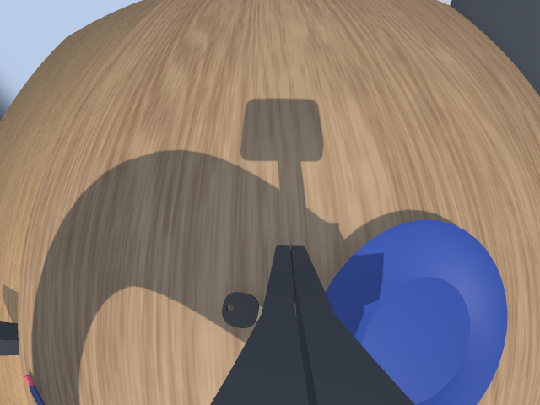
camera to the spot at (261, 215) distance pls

0.135 m

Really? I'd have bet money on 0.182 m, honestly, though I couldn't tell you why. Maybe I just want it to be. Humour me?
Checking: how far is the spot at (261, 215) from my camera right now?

0.135 m

